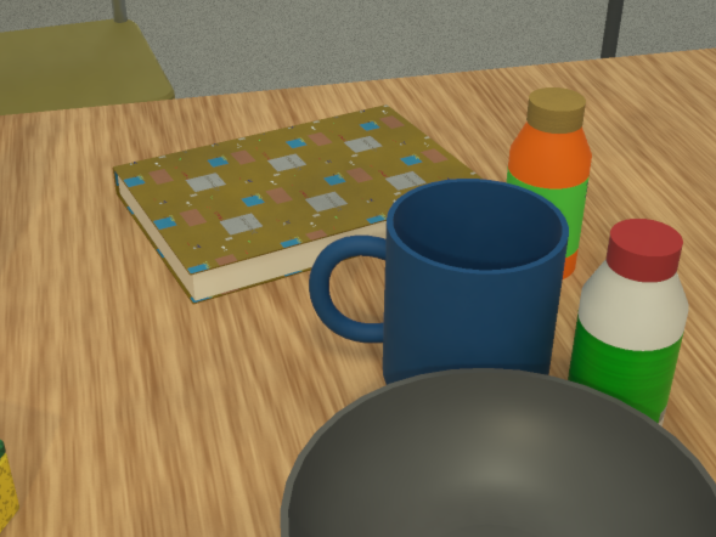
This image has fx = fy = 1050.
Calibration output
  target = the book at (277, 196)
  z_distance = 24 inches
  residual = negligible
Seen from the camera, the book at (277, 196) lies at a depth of 24 inches.
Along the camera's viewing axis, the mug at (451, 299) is 17 inches out.
